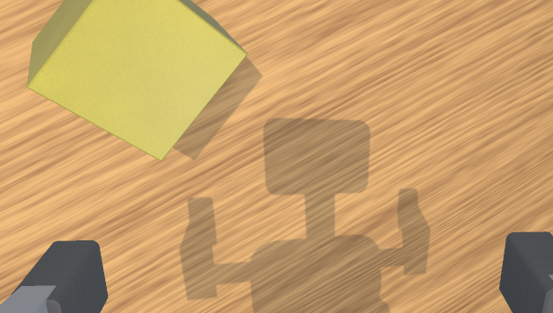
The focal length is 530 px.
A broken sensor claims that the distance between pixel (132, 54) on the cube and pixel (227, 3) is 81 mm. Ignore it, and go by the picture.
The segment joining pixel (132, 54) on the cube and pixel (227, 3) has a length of 69 mm.
